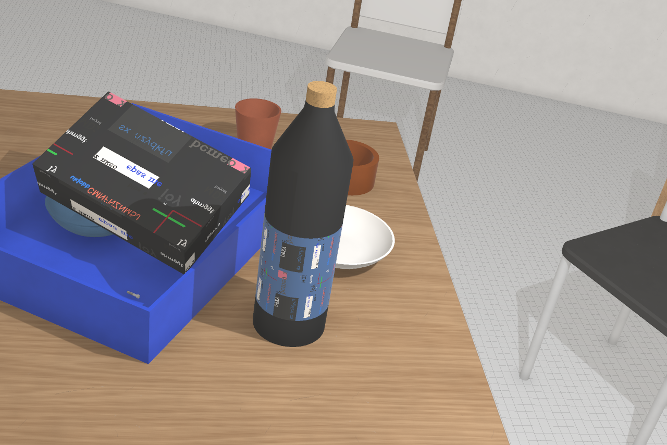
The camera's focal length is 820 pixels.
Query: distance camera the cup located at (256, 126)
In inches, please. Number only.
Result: 50.1
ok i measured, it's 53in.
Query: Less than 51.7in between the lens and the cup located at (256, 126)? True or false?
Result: false
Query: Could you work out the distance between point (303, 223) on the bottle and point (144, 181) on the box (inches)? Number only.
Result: 10.7
